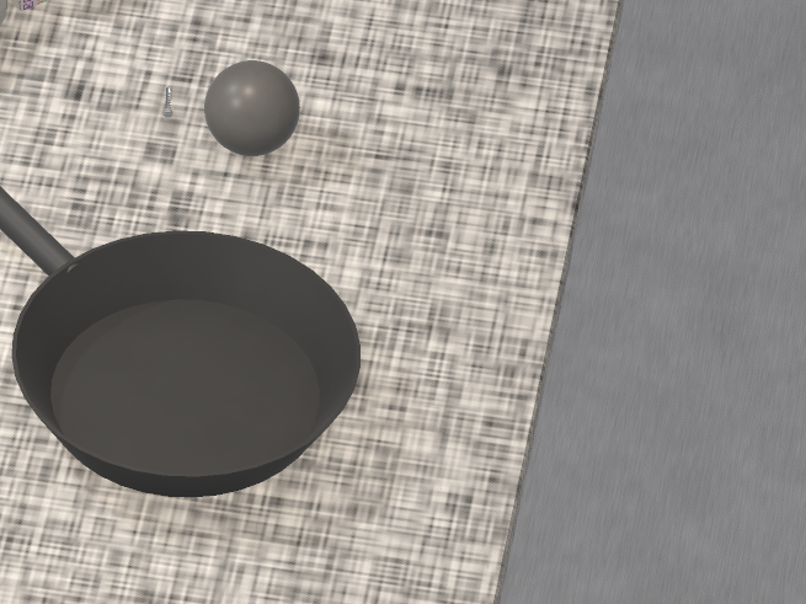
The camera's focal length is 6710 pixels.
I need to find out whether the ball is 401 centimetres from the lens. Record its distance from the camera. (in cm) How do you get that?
Real size ≈ 6.7 cm
Endpoints: (204, 108), (299, 108)
Apparent size = 299 - 204 = 95 px
Distance from the camera = focal length × real size / apparent size = 6710 × 6.7 / 95 = 473.2 cm
